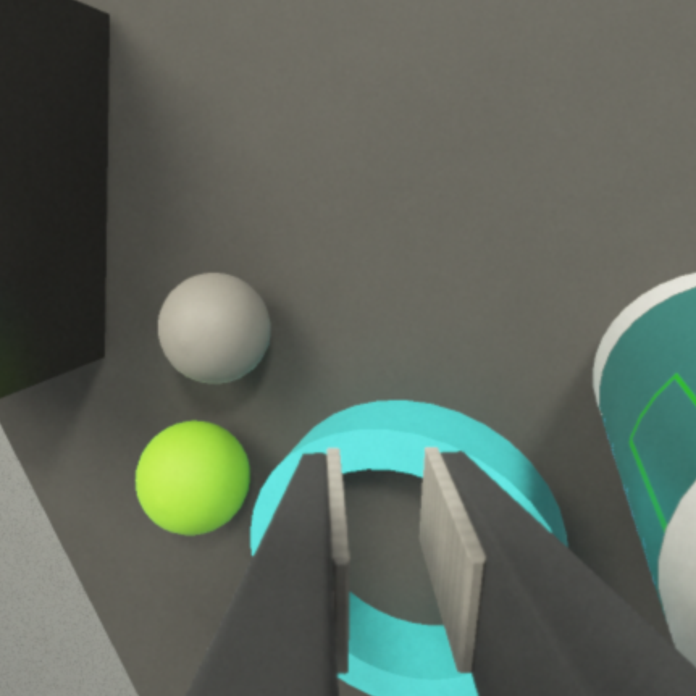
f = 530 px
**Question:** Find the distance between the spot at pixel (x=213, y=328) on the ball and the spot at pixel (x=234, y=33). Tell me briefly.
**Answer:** Roughly 9.1cm in a straight line.

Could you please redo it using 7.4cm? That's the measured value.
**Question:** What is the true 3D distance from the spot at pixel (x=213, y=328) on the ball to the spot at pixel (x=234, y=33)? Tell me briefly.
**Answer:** Straight line: 7.4cm.

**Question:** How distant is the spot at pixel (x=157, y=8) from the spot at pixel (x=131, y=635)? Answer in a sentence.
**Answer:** I get 21.8cm.

